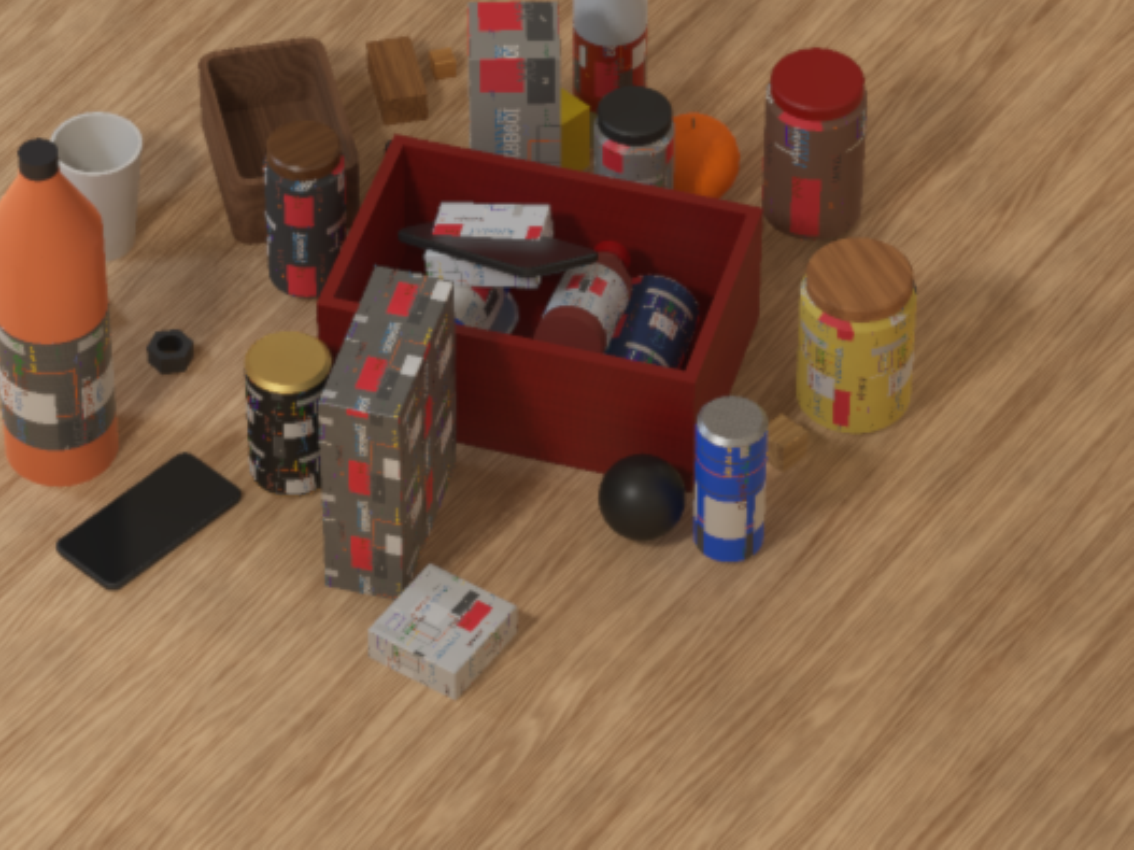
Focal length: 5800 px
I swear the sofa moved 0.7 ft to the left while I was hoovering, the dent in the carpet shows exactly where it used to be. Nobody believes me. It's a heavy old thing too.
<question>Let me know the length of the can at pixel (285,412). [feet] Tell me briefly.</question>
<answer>The longest visible dimension of the can at pixel (285,412) is 0.4 ft.</answer>
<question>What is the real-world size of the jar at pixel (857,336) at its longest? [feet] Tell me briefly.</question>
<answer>The span of the jar at pixel (857,336) along its longest direction is 0.5 ft.</answer>
